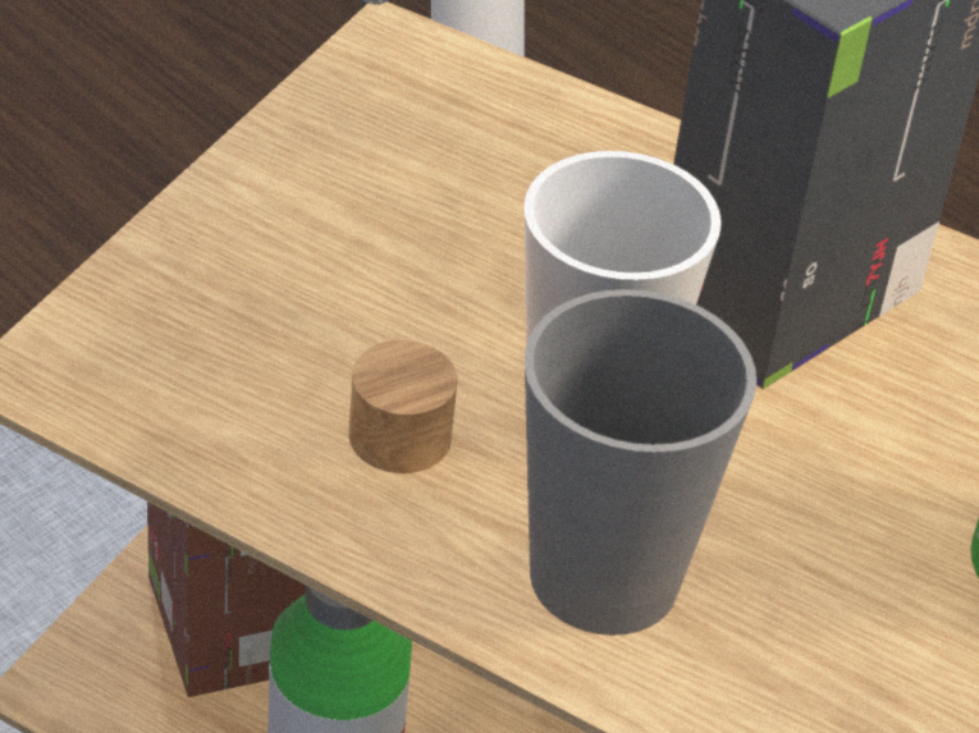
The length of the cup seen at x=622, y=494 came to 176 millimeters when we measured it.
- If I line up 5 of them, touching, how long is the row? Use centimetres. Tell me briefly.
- Going by the figure you gave, it's 88 centimetres.
